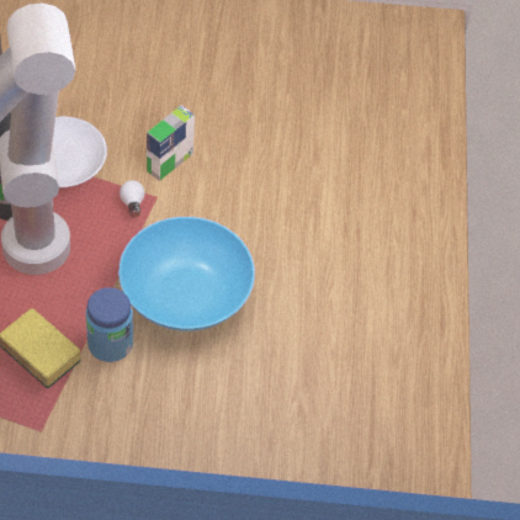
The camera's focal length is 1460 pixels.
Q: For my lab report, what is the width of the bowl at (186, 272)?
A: approximately 0.18 m
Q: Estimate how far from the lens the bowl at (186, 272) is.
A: approximately 2.04 m
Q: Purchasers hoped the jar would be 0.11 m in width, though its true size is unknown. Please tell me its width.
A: approximately 0.06 m
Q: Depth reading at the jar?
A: approximately 1.88 m
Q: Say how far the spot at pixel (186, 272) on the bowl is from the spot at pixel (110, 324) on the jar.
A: approximately 0.2 m
